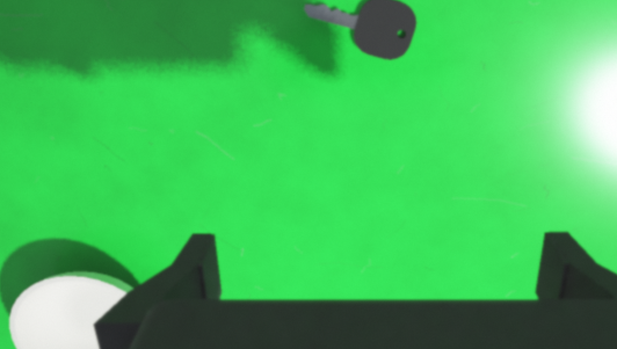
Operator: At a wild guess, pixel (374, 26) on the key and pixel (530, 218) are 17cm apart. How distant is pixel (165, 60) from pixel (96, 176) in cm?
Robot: 8
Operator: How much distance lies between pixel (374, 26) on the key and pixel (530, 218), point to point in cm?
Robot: 13.7
